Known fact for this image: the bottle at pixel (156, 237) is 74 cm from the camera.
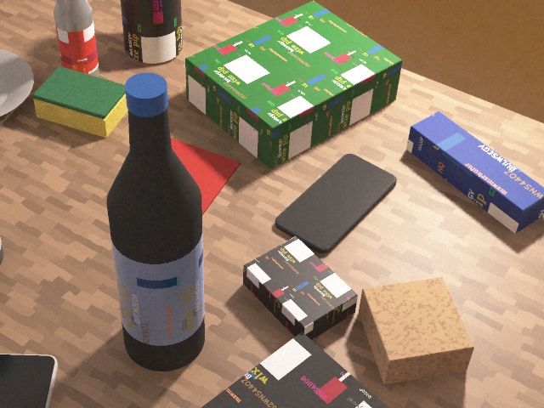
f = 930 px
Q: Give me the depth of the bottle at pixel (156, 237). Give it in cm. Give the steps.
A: Distance from the camera = 74.0 cm (given)
So the depth is 74.0 cm.
